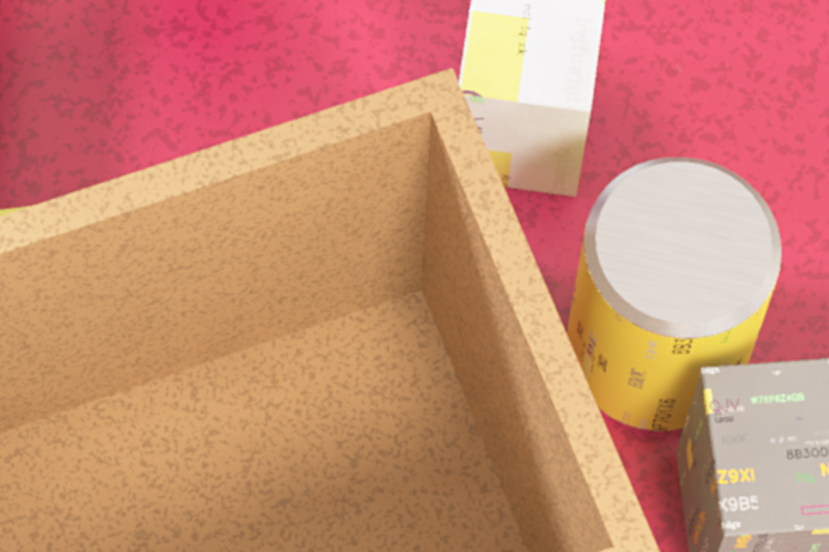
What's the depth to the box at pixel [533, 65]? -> roughly 1144 millimeters
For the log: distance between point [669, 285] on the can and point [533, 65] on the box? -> roughly 119 millimeters
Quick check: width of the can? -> roughly 71 millimeters
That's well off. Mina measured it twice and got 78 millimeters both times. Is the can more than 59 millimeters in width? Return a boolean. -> true
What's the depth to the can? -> roughly 1179 millimeters
